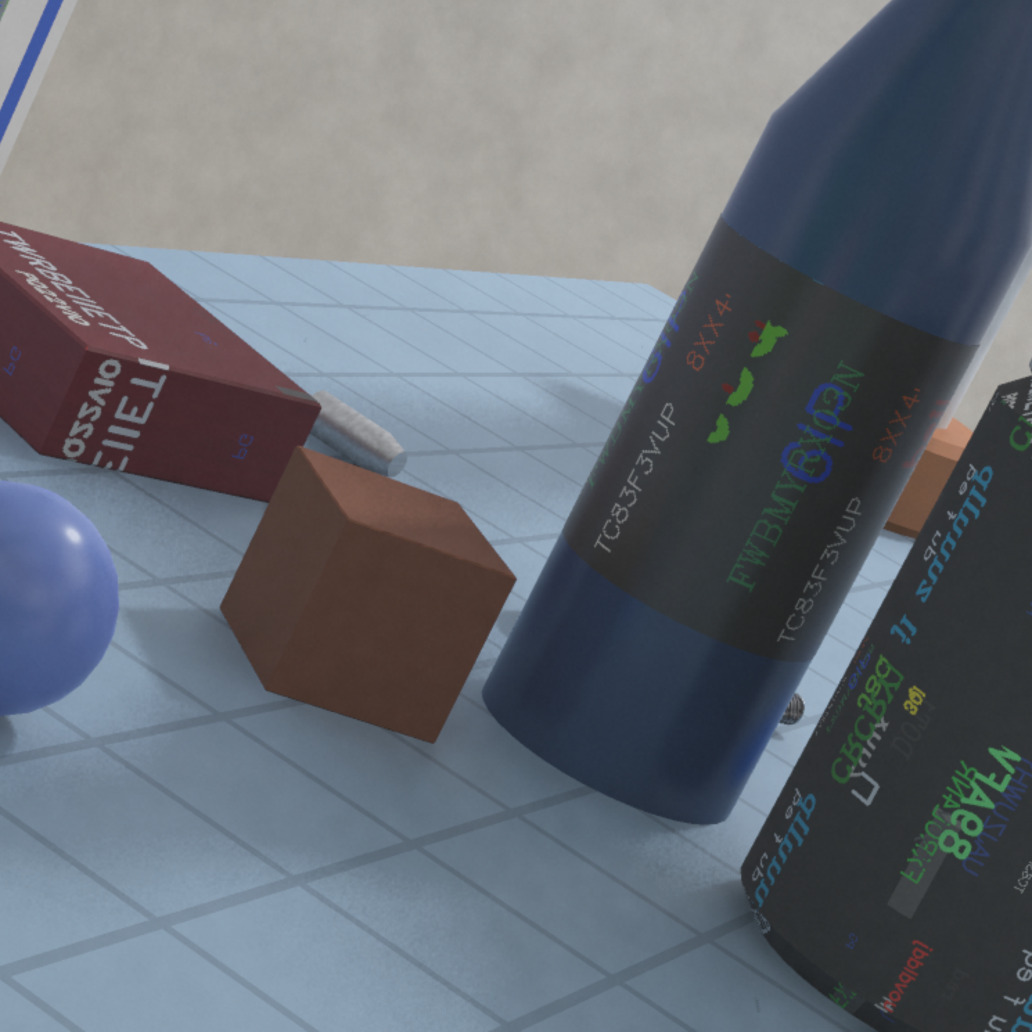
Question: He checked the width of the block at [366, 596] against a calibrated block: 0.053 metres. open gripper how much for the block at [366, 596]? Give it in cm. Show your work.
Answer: Actual size ≈ 5.3 cm (from the question)
There's nothing to calculate: the width is 5.3 cm.
